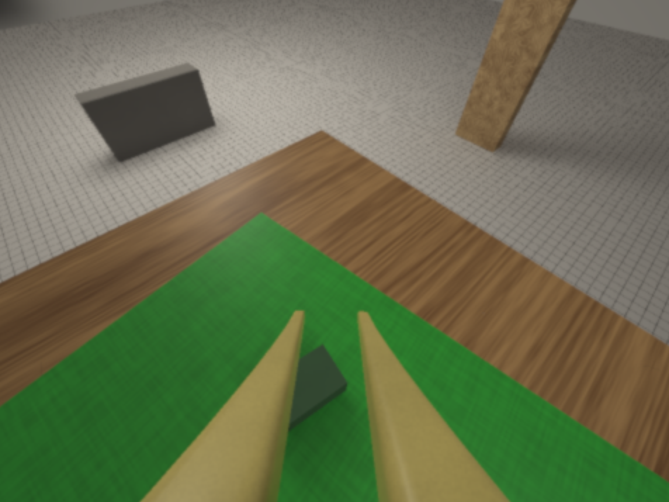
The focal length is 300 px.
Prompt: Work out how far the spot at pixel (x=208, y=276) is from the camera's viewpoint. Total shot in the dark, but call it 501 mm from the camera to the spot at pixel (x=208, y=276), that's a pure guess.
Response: 232 mm.

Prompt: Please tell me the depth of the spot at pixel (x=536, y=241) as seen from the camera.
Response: 1227 mm.

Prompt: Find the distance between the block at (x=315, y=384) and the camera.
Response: 169 mm.

